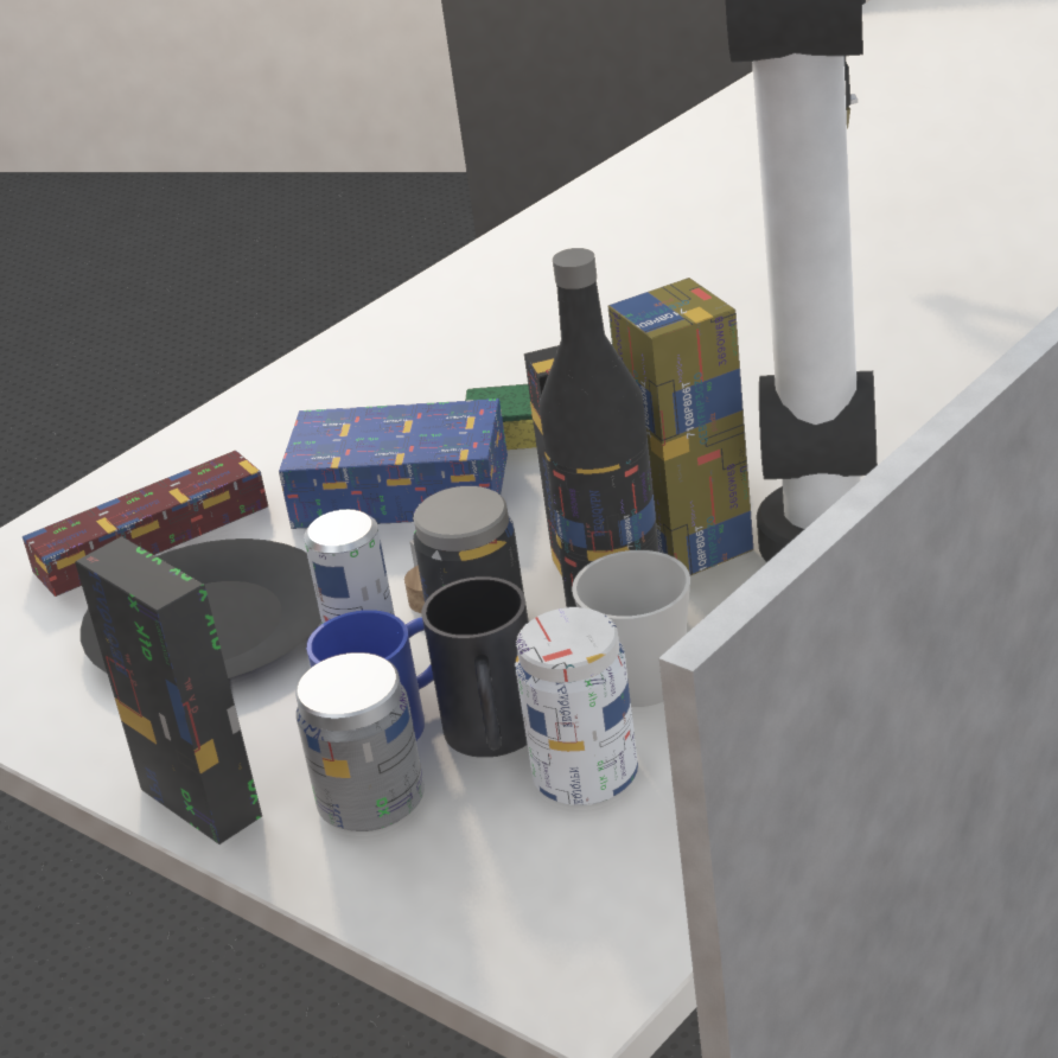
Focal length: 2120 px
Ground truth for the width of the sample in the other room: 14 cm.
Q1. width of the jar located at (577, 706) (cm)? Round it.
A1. Something like 7 cm.

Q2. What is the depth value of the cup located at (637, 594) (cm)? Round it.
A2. The camera is 156 cm from the cup located at (637, 594).

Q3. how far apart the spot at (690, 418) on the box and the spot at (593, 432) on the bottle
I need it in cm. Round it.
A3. roughly 11 cm

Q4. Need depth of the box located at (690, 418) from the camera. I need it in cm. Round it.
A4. I'd say 160 cm.

